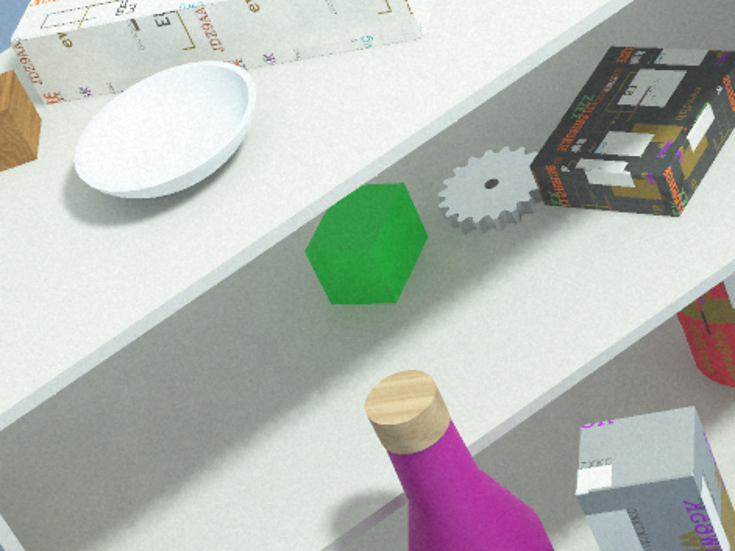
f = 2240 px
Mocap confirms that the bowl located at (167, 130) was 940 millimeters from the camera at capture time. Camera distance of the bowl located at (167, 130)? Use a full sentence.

In camera coordinates, the bowl located at (167, 130) has a depth of 940 millimeters.

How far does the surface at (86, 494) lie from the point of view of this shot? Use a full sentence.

The camera is separated from the surface at (86, 494) by 1032 millimeters.

